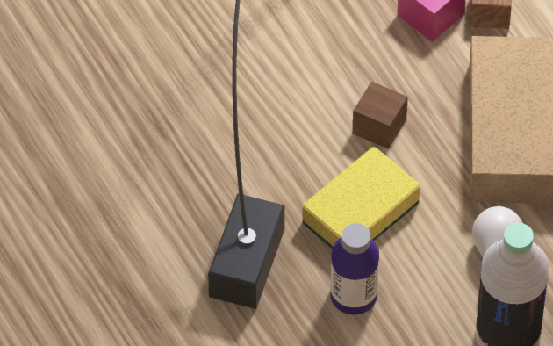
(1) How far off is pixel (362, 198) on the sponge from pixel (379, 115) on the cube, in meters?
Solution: Approximately 0.1 m.
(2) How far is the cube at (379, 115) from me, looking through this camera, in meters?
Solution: Approximately 3.97 m.
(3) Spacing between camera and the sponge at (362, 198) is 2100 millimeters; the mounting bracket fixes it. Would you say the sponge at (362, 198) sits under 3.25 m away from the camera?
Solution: Yes.
